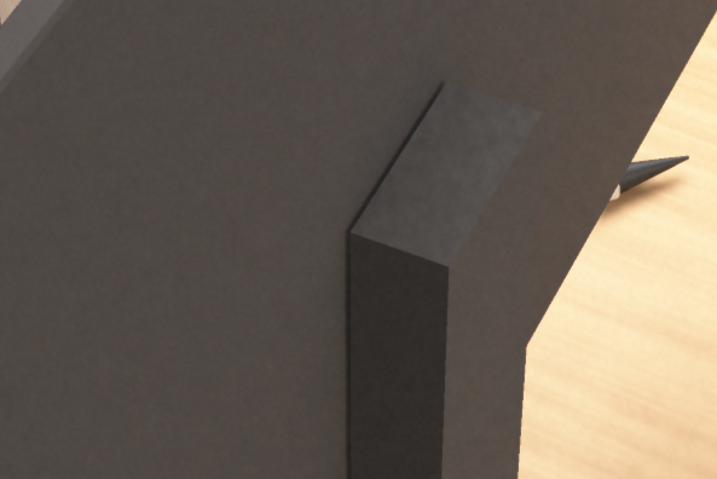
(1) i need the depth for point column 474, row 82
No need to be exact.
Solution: around 29 inches
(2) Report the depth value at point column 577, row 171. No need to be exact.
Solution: around 34 inches
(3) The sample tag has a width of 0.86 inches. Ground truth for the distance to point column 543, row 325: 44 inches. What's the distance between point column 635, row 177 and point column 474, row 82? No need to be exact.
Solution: around 14 inches
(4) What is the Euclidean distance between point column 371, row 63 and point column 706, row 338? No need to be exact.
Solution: around 17 inches
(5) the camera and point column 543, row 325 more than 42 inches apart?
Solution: yep
